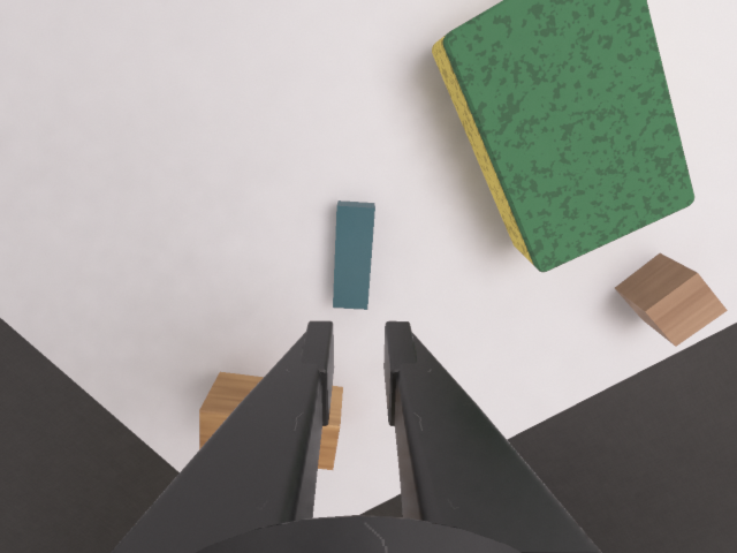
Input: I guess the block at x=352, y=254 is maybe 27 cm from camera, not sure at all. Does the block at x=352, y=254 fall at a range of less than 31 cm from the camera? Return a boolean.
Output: true
